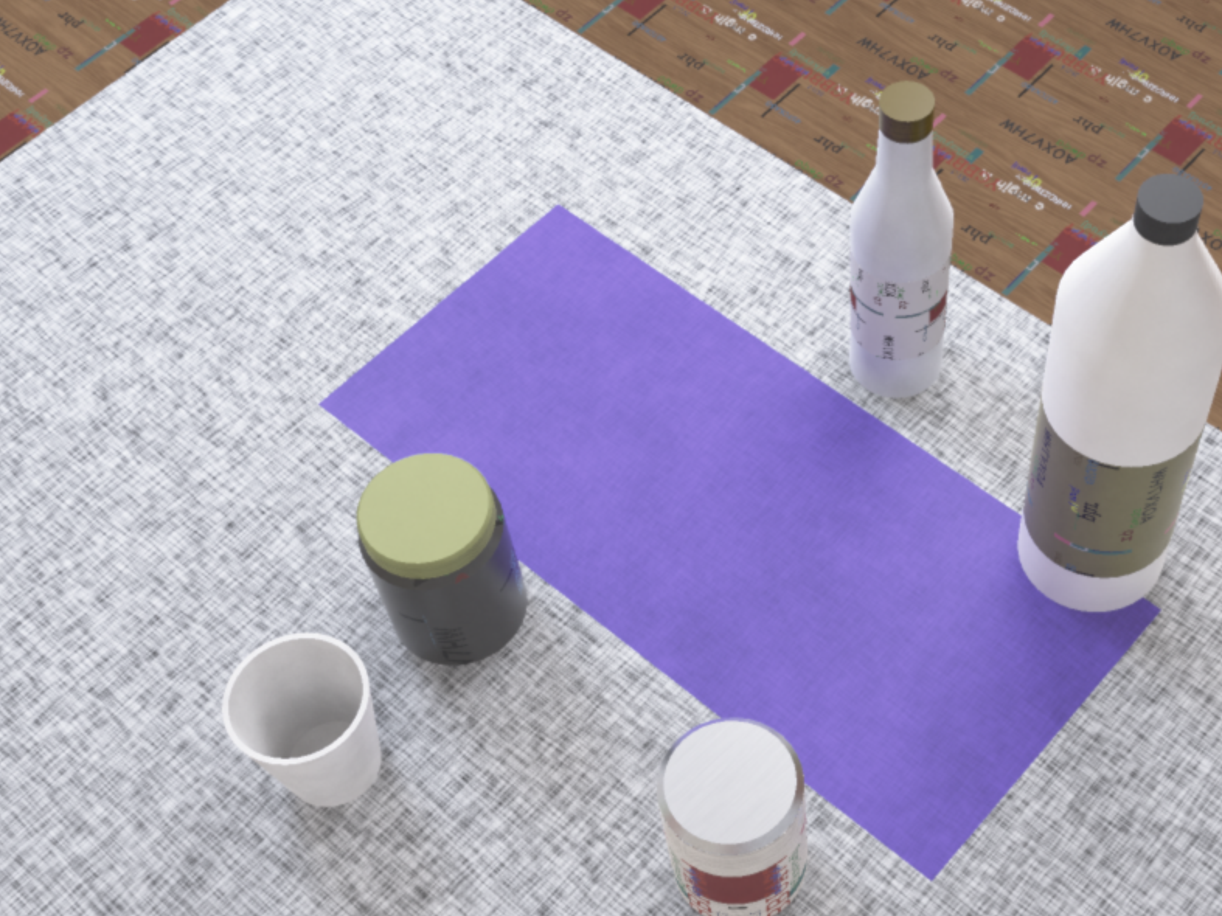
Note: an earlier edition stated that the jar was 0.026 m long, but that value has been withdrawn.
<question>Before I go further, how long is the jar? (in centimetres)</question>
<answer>12.7 cm</answer>
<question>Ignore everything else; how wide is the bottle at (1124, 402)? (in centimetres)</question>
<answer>8.5 cm</answer>
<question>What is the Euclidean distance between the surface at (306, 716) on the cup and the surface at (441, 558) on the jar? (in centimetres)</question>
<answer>14.1 cm</answer>
